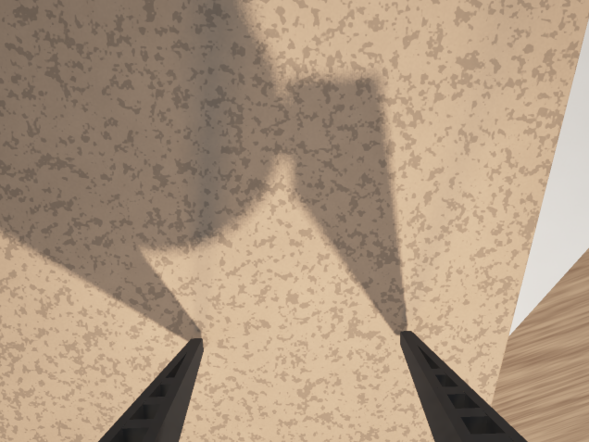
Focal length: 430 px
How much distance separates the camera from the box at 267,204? 124 mm
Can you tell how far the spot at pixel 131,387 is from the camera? 143 mm
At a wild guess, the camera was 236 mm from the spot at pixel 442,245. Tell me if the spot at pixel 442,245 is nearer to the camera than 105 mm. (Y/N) N
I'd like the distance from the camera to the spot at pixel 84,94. 114 mm
